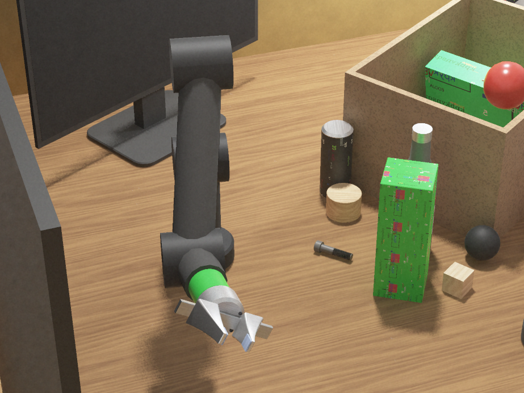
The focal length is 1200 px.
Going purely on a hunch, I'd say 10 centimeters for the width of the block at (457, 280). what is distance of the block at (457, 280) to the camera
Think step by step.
Actual size ≈ 5.0 cm
Edge pixels: (443, 274), (472, 286)
Size in the image = √((472 − 443)² + (286 − 274)²) = 31 px
Depth = focal length × actual size / size in the image = 1200 × 5.0 / 31 = 193.5 cm
